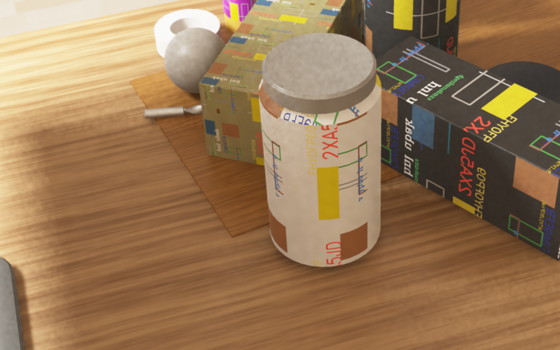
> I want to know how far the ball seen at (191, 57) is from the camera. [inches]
35.8
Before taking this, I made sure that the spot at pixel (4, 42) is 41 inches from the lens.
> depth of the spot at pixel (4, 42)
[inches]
41
